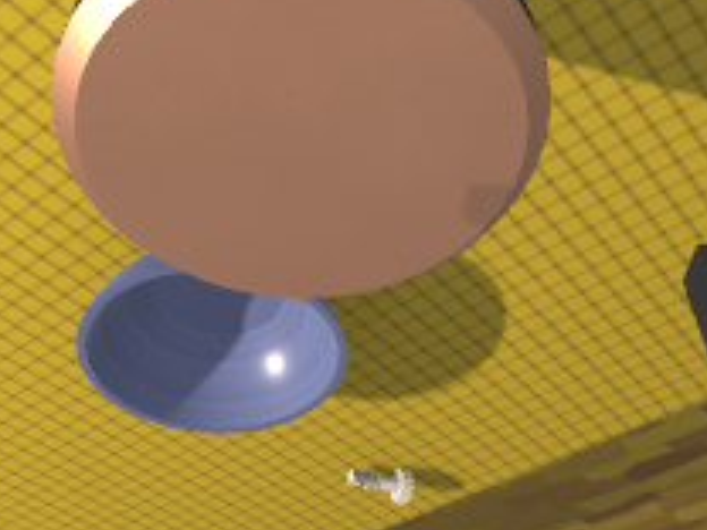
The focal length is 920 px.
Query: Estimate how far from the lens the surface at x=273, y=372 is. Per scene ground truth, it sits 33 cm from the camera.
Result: 33 cm from the camera.
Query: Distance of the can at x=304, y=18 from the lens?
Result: That's 11.7 cm.
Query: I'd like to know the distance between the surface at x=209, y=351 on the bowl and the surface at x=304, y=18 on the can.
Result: I get 22.9 cm.
